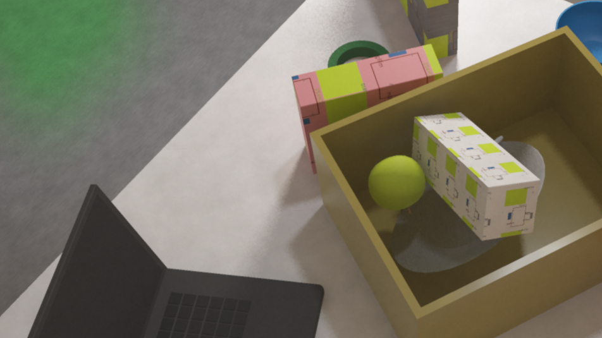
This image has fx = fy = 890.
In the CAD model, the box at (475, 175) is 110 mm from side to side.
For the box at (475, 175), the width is 110 mm.
